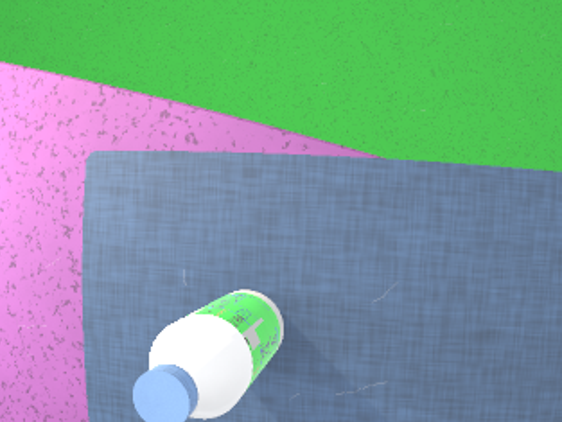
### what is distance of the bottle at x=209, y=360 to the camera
279 mm.

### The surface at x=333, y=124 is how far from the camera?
Estimated at 1181 mm.

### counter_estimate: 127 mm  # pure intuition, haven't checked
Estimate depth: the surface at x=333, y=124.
Roughly 1181 mm.

